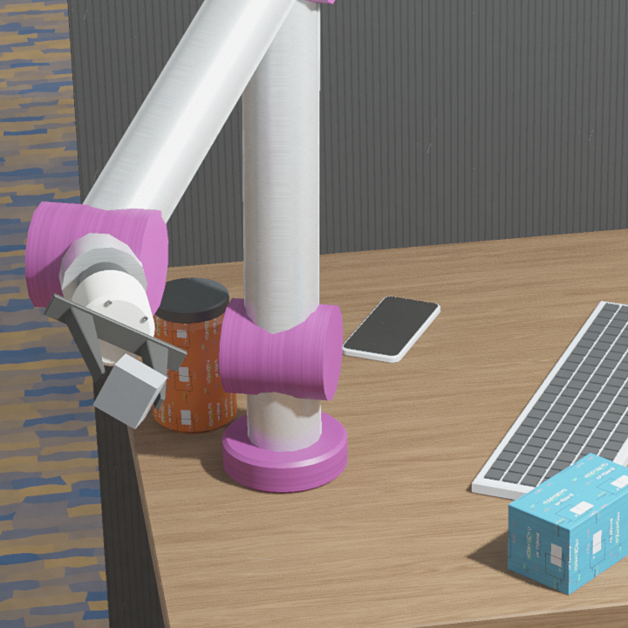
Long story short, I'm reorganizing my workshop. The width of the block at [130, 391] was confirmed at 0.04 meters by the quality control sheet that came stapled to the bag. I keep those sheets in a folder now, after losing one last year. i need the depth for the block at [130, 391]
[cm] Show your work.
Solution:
Physical span = 4.0 cm (your figure)
Endpoints: (107, 378), (152, 404)
Span in the image = √((152 - 107)² + (404 - 378)²) = 52 px
Focal length ≈ 2780 px
Depth = focal length × physical span / span in the image = 2780 × 4.0 / 52 = 213.8 cm
